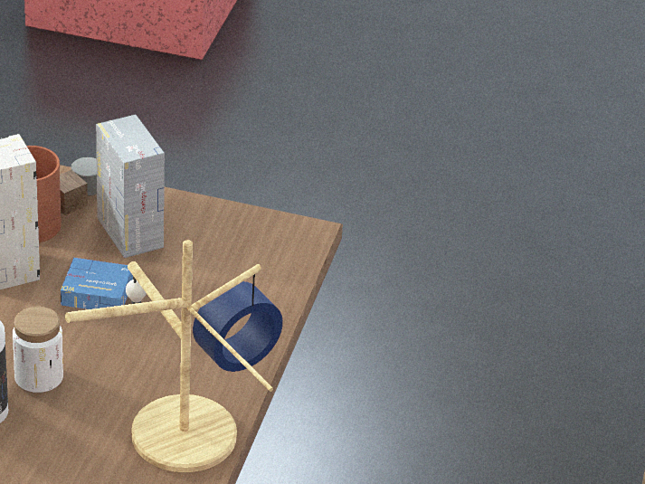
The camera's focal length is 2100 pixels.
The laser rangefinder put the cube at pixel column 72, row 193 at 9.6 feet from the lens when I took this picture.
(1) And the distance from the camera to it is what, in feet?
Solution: 9.6 feet
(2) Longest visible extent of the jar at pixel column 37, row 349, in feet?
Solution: 0.4 feet
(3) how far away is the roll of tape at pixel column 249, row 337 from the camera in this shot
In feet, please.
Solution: 8.5 feet
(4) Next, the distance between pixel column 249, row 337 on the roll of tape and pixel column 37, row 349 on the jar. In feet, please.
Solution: 0.9 feet
